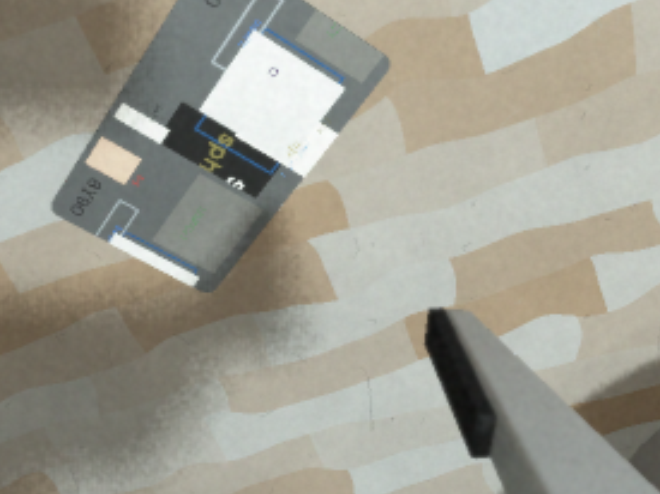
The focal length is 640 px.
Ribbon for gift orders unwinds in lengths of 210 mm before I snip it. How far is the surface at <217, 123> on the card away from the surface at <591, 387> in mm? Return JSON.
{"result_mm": 150}
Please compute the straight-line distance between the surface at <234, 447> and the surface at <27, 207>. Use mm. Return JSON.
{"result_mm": 110}
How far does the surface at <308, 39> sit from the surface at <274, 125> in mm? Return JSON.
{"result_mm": 24}
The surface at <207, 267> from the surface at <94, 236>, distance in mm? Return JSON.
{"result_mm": 34}
